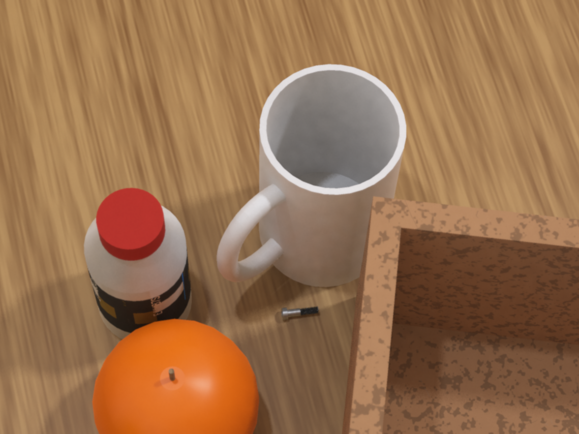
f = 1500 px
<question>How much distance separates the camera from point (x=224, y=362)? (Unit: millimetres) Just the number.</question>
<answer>679</answer>
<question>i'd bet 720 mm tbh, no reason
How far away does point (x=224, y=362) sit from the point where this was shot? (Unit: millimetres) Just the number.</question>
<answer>679</answer>
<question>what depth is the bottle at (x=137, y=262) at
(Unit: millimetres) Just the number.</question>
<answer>674</answer>
